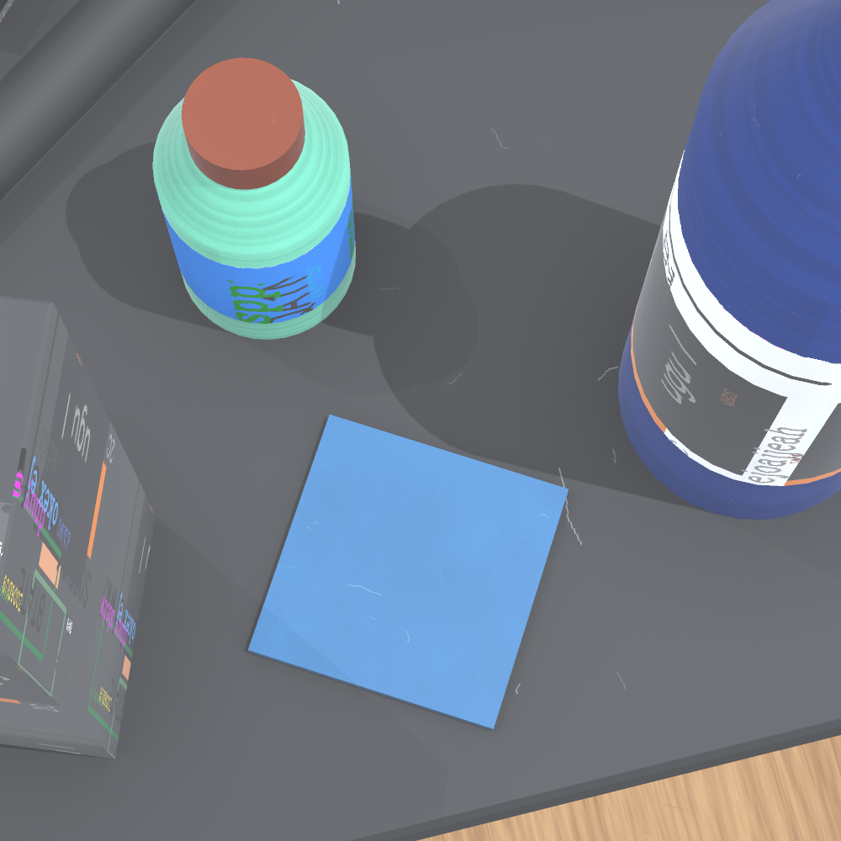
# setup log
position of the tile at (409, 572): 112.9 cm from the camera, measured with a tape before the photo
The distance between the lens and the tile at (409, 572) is 112.9 cm.
